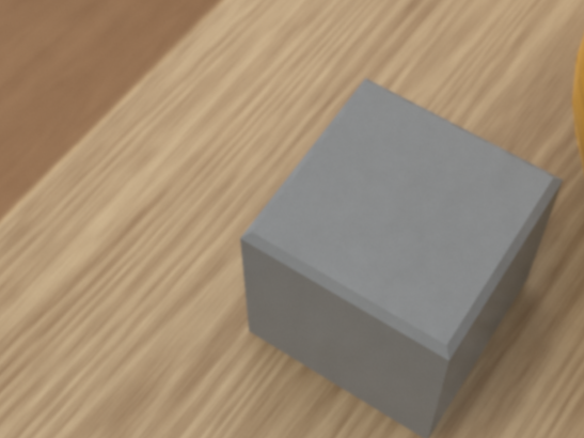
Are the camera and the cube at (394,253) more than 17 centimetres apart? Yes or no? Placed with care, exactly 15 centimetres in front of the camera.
no

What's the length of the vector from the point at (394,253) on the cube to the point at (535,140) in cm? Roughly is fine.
6 centimetres

